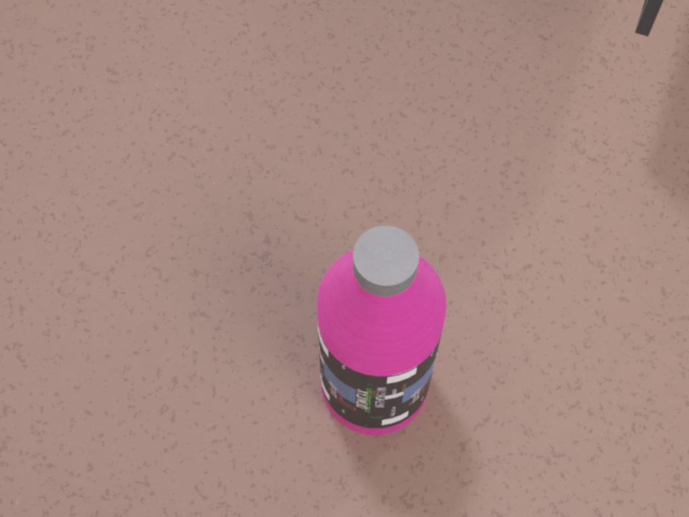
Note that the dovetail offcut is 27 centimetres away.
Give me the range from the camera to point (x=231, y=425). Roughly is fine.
About 66 centimetres.
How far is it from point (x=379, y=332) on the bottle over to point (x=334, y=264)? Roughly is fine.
About 5 centimetres.
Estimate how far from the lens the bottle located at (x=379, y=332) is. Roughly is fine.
About 53 centimetres.
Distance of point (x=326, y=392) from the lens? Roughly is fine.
About 64 centimetres.
